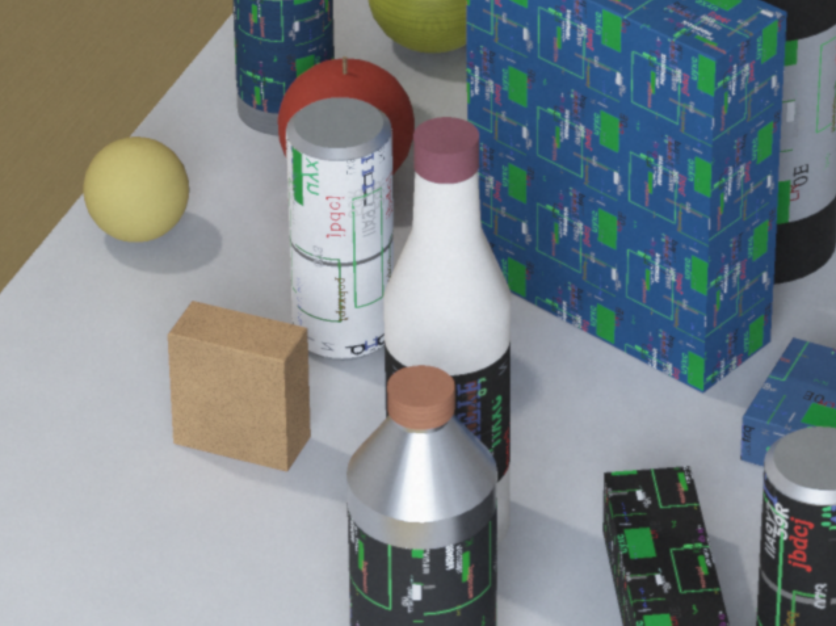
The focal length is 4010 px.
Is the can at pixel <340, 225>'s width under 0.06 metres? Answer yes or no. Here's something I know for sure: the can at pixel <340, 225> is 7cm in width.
No

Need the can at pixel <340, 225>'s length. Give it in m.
0.19 metres

